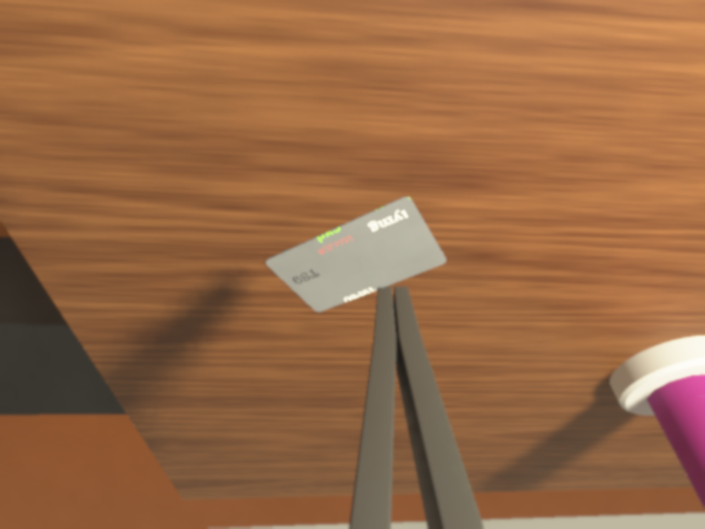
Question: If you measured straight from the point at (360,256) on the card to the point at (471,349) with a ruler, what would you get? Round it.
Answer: 13 cm.

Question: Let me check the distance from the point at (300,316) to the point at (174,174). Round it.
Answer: 12 cm.

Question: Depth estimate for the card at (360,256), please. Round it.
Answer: 24 cm.

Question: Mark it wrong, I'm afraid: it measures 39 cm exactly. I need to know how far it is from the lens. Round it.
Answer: 39 cm.

